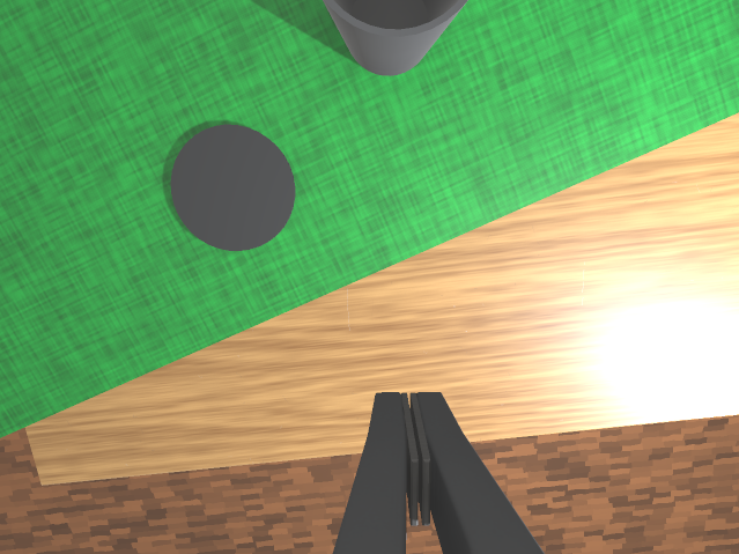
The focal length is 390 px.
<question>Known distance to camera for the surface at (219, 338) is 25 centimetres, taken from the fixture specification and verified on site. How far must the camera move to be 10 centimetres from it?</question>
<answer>Going by the figure you gave, it's 15 centimetres.</answer>
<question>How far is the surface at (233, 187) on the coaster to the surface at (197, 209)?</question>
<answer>I get 2.6 centimetres.</answer>
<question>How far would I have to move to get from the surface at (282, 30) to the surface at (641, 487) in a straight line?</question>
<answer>I get 121.1 centimetres.</answer>
